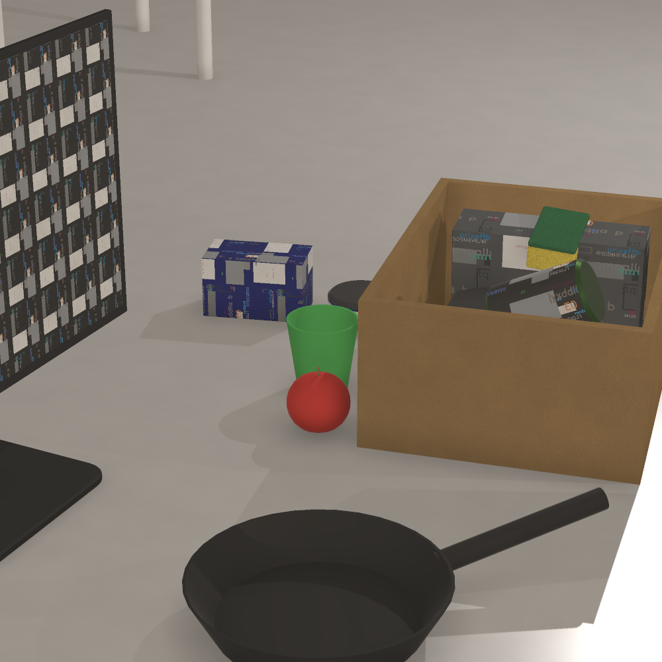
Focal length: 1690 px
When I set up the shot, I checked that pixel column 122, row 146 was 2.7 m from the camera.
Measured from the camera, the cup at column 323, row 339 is 1.8 m away.
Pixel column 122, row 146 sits 2.7 m from the camera.
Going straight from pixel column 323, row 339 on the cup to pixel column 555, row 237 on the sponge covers 0.3 m.
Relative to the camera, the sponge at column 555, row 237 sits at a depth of 1.9 m.
